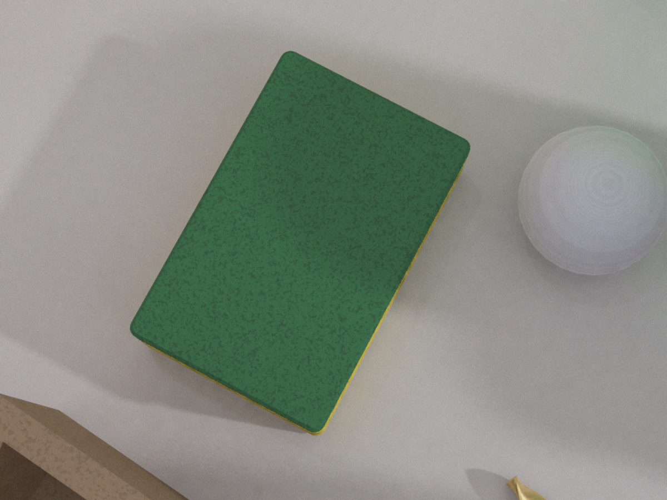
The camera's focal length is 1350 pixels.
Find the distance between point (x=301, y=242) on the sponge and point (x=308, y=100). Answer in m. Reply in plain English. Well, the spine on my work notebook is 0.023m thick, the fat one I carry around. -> The vector from point (x=301, y=242) on the sponge to point (x=308, y=100) has a length of 0.041m.
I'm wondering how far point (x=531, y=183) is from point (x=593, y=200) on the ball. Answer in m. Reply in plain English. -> The 3D distance between point (x=593, y=200) on the ball and point (x=531, y=183) comes to 0.02m.
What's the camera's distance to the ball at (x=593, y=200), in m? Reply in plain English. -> In camera coordinates, the ball at (x=593, y=200) has a depth of 0.365m.
